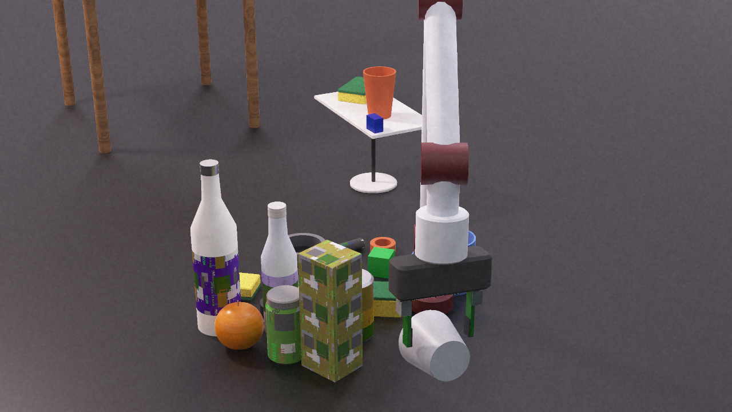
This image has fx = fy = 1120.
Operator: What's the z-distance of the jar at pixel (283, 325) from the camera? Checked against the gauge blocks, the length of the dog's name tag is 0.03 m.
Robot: ~1.78 m.
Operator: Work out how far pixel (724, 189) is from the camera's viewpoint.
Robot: ~2.45 m.
